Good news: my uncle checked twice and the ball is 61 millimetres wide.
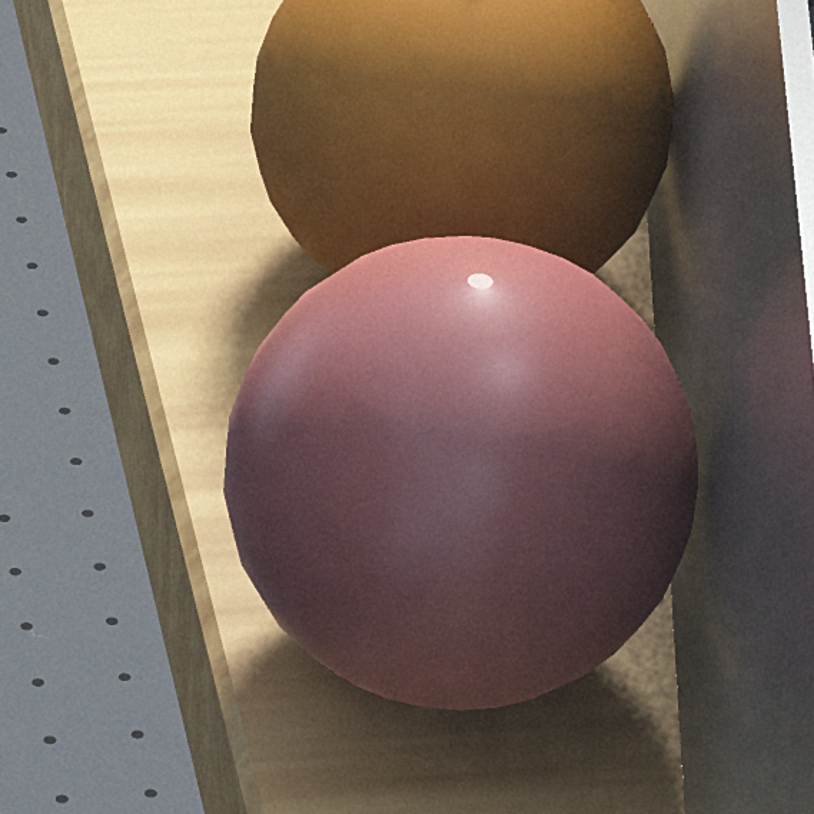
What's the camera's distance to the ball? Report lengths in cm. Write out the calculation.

True size ≈ 6.1 cm (your figure)
Edge pixels: (225, 472), (697, 472)
Apparent size = 697 − 225 = 472 px
Focal length ≈ 5370 px
Depth = focal length × true size ÷ apparent size = 5370 × 6.1 ÷ 472 = 69.4 cm
